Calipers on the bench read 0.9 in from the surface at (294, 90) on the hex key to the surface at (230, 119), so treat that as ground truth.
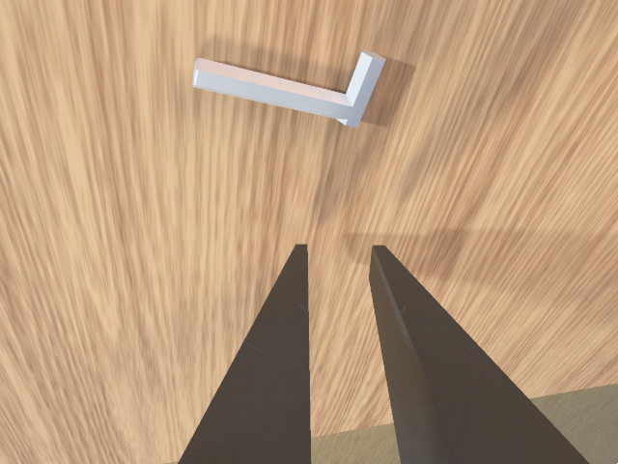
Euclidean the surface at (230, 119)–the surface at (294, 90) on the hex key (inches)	0.9
